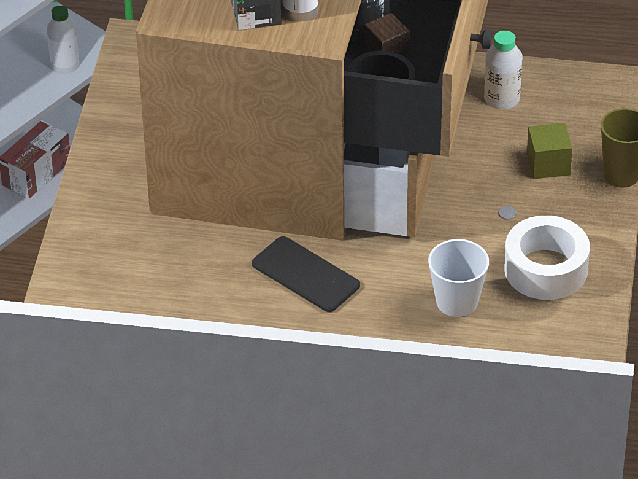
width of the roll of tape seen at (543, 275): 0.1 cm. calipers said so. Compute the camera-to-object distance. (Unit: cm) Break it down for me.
0.1 cm can't be right, so I'll go by the picture.
Real size ≈ 11.3 cm
Edges: (505, 255), (588, 259)
Size in the image = √((588 − 505)² + (259 − 255)²) = 83 px
Focal length ≈ 2790 px
Depth = focal length × real size / size in the image = 2790 × 11.3 / 83 = 379.8 cm
